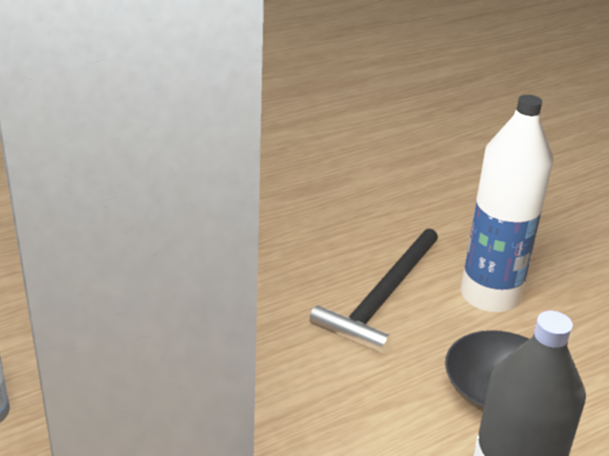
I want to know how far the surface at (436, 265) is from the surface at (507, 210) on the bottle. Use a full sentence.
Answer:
The Euclidean distance from the surface at (507, 210) on the bottle to the surface at (436, 265) measures 20.8 cm.
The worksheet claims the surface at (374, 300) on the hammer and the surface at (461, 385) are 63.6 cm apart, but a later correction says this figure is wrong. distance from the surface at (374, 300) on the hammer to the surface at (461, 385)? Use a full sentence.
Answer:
The direct distance between the surface at (374, 300) on the hammer and the surface at (461, 385) works out to 17.8 cm.
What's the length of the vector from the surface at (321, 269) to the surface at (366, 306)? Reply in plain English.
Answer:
Straight-line distance, the surface at (321, 269) to the surface at (366, 306): 12.9 cm.
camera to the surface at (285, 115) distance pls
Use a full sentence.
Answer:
The camera is separated from the surface at (285, 115) by 175.4 cm.
